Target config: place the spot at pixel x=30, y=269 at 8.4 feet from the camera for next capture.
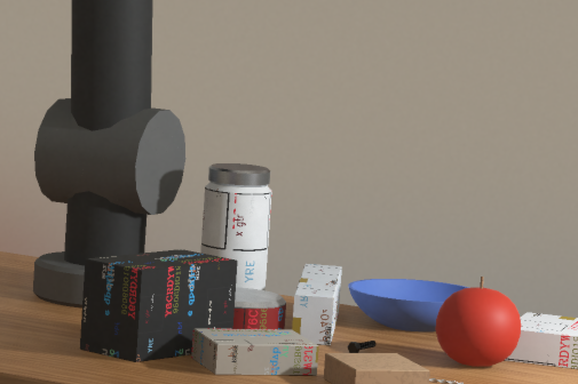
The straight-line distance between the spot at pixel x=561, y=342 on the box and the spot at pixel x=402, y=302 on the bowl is 0.5 feet.
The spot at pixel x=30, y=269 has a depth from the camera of 9.7 feet.
